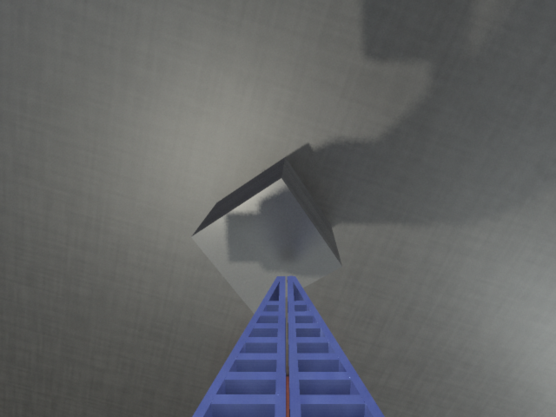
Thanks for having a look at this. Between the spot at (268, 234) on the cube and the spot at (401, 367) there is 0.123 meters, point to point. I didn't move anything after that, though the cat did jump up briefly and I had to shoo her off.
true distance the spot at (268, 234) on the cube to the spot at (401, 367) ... 0.123 meters.
